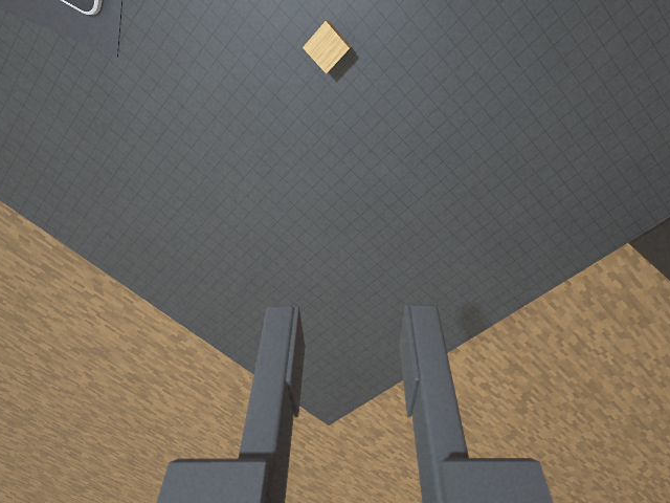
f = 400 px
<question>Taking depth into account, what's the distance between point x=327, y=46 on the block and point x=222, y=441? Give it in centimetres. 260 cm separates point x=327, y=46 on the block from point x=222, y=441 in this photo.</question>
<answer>260 cm.</answer>
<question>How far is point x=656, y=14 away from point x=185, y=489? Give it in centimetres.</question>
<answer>About 48.8 cm.</answer>
